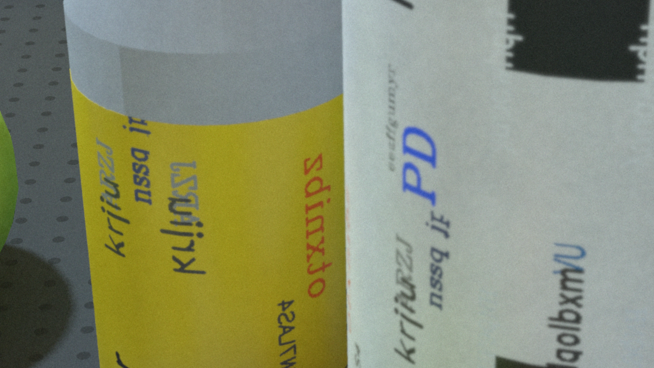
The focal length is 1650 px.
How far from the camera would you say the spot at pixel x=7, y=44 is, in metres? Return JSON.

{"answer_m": 0.595}

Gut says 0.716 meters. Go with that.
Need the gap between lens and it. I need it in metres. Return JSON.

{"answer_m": 0.595}

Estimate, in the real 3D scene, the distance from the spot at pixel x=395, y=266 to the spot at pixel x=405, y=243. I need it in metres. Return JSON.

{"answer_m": 0.006}

